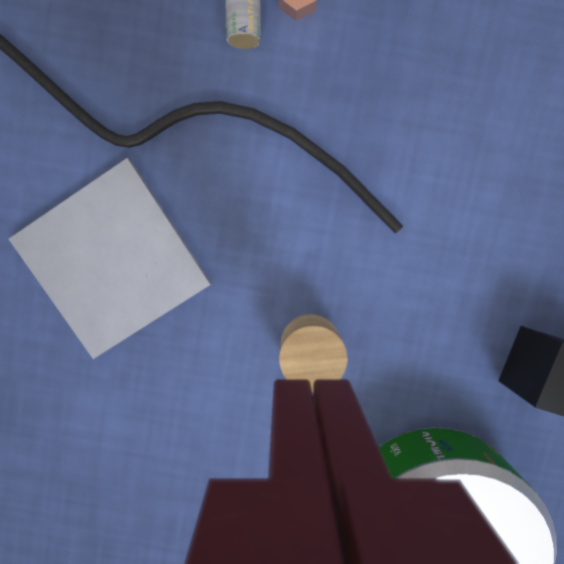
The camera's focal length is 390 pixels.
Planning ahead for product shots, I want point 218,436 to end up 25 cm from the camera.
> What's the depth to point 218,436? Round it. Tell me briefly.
19 cm from the camera.
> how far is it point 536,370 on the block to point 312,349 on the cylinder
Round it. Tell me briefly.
~10 cm
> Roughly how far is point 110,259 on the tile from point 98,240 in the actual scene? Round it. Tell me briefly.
The distance is about 1 cm.
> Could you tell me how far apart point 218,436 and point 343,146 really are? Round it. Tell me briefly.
That's roughly 15 cm.
